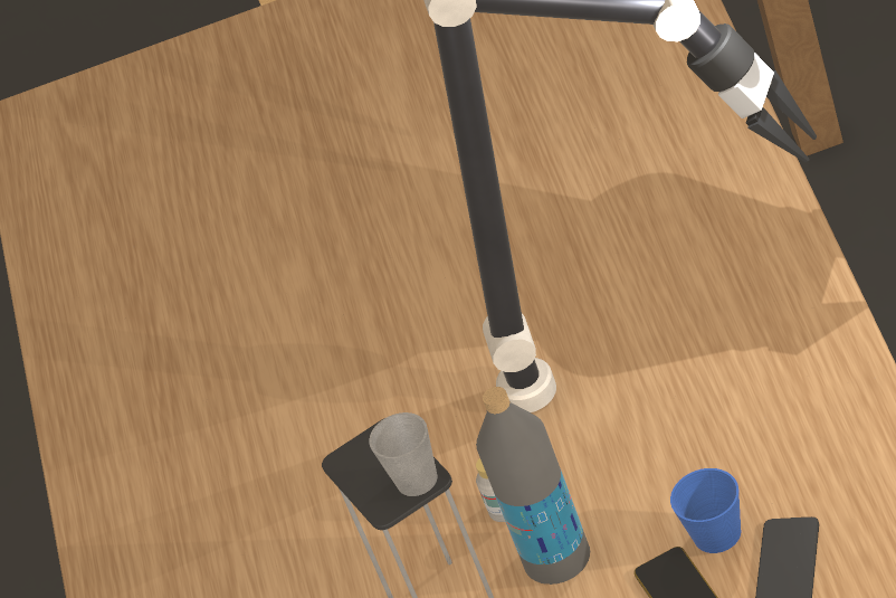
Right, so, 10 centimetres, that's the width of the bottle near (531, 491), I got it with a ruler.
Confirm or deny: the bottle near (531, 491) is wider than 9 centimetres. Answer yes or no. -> yes
